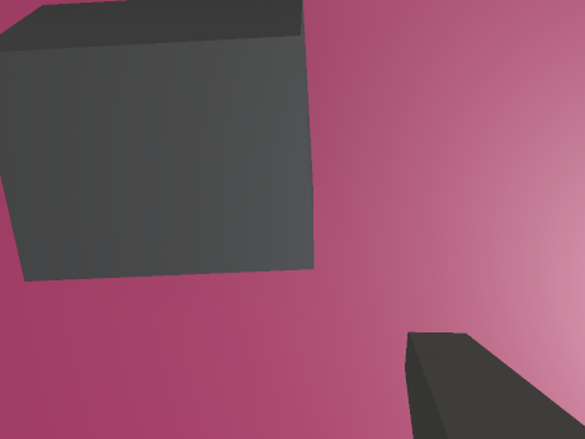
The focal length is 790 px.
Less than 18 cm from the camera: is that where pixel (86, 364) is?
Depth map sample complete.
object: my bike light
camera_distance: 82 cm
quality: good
No.
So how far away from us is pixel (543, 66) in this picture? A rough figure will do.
19 cm.
